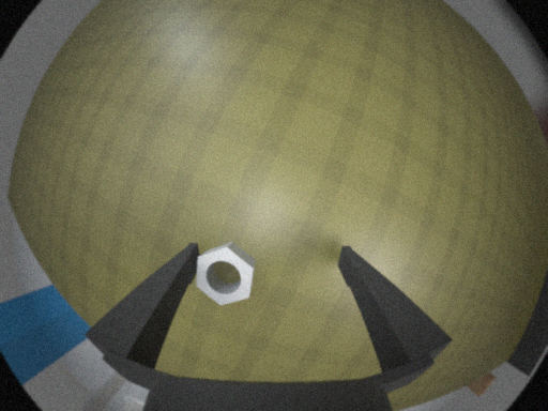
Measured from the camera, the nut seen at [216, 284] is 131mm away.
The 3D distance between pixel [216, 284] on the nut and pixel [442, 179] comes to 231mm.
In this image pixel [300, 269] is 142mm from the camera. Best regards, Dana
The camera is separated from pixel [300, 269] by 142mm.
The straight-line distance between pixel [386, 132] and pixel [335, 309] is 162mm.
